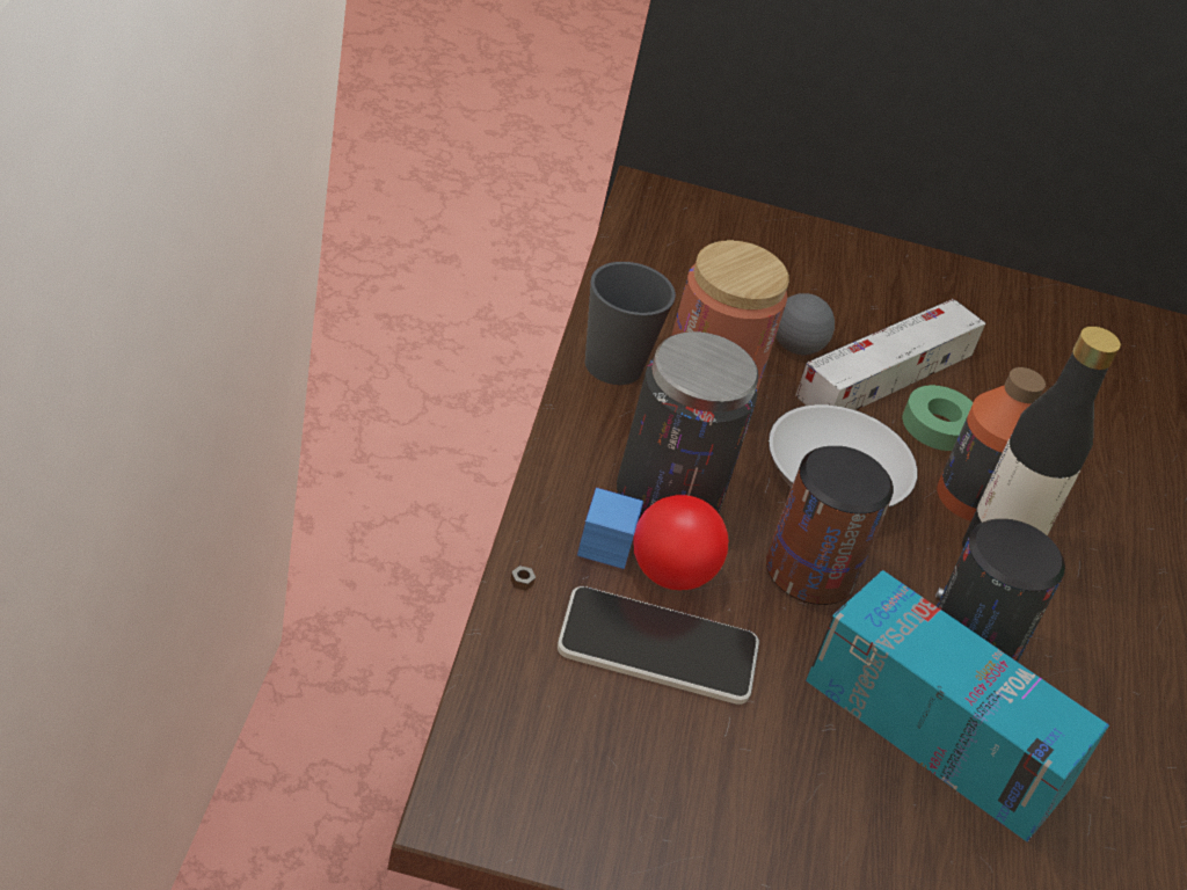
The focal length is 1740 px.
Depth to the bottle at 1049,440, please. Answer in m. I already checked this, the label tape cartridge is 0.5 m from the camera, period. 1.3 m
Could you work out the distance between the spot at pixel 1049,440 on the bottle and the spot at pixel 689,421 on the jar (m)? 0.3 m
